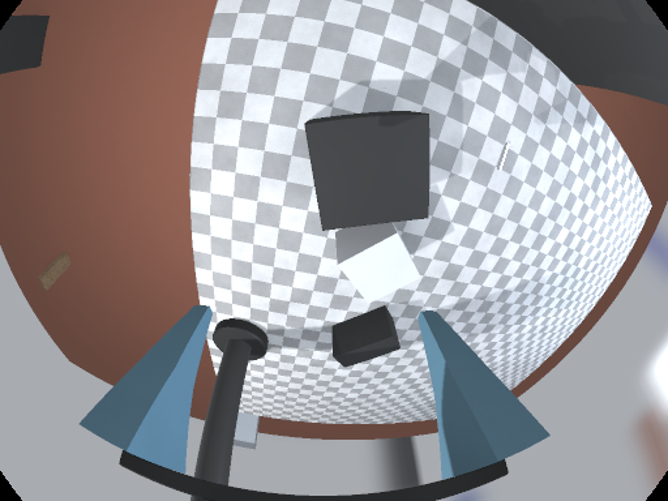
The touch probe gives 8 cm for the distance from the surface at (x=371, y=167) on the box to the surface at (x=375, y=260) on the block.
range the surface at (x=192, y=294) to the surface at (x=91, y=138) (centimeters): 119
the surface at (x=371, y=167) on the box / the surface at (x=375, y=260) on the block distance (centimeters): 8
